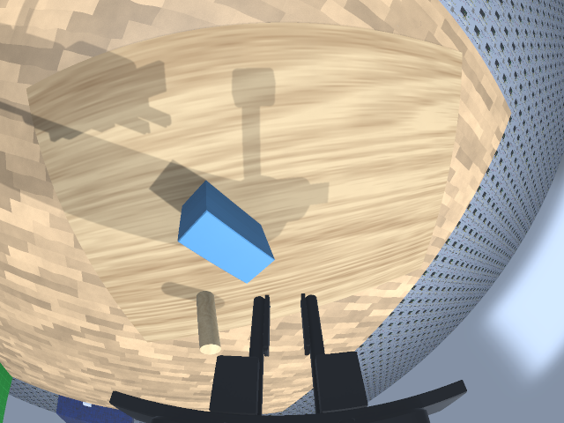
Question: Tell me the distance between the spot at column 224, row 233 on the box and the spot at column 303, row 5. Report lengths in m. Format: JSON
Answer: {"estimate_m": 0.218}

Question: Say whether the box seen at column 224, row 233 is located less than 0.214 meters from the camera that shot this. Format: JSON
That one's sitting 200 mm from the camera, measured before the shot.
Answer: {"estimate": true}

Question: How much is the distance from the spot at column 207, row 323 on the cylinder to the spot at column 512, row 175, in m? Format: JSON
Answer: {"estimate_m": 2.717}

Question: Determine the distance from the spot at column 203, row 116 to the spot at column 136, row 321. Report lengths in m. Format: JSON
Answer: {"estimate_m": 0.307}

